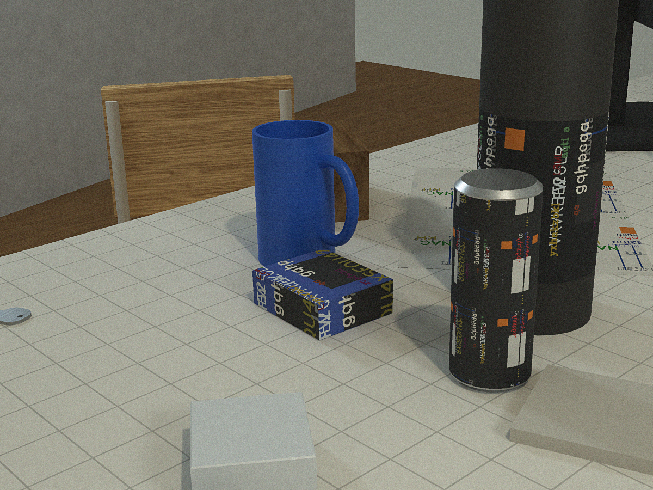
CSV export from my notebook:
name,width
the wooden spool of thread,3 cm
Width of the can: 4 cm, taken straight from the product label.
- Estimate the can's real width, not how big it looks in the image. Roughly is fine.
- 4 cm
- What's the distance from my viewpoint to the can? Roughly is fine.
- 44 cm
